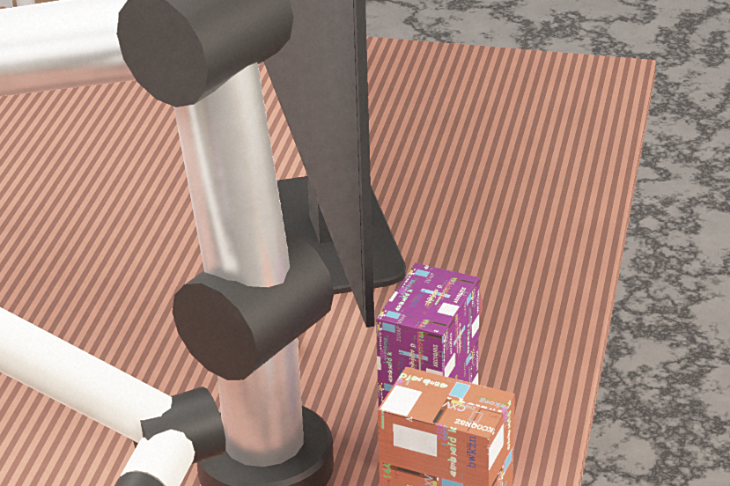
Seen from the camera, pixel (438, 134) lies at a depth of 2.16 m.
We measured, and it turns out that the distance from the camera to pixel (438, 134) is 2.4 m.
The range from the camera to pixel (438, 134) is 2.4 m.
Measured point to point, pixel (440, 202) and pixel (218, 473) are 0.59 m apart.
